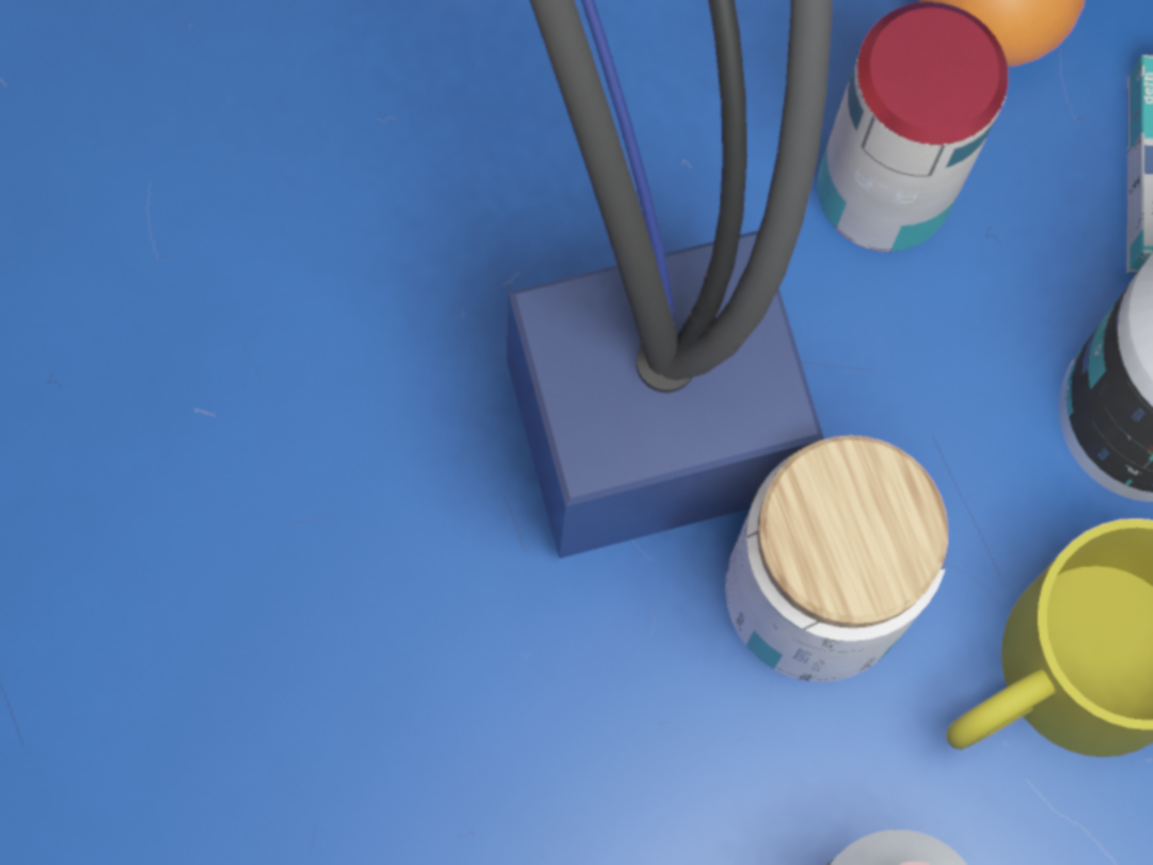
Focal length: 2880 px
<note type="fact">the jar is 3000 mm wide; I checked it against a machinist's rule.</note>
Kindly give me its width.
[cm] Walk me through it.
3000 mm can't be right, so I'll go by the picture.
Depth ≈ 96.3 cm
Endpoints: (748, 515), (926, 604)
Span in the image = √((926 - 748)² + (604 - 515)²) = 199 px
Real span = depth × span in the image / focal length = 96.3 × 199 / 2880 = 6.7 cm
